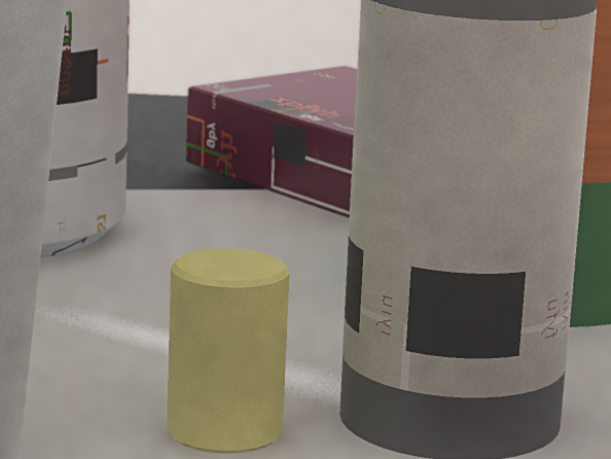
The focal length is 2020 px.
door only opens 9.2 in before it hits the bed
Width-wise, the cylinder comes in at 1 in.
